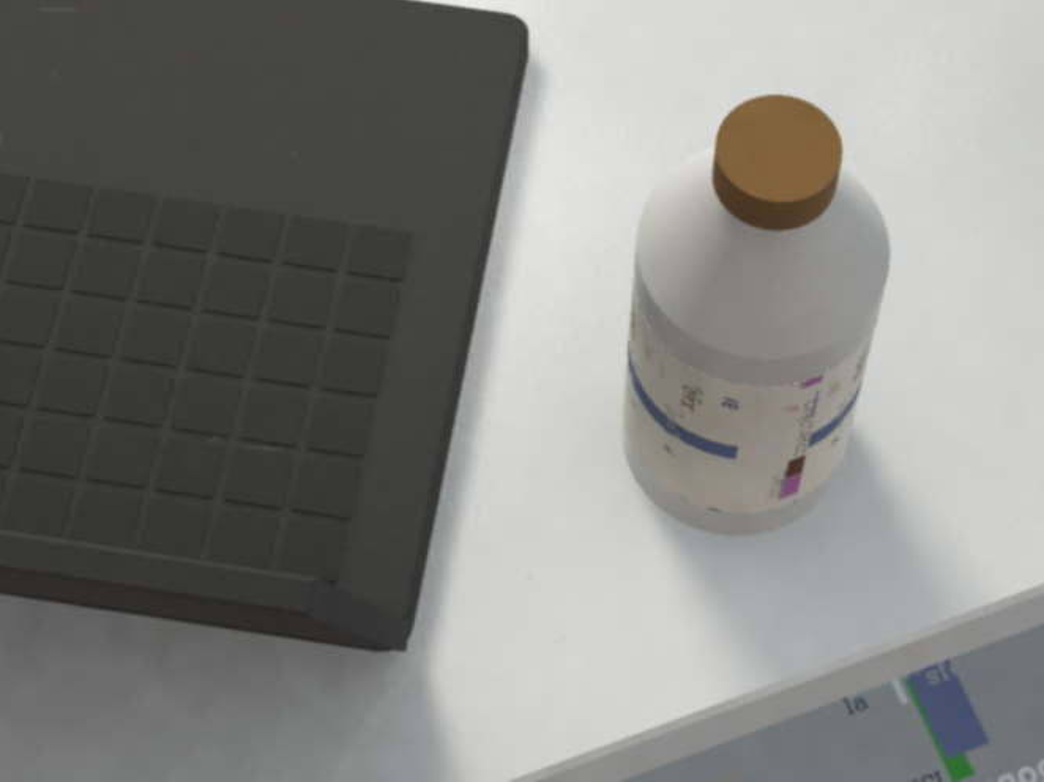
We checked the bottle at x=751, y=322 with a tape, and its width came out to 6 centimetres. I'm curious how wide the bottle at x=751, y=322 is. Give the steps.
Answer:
True size = 6.0 cm (given)
No estimate is needed, so the answer is 6.0 cm.
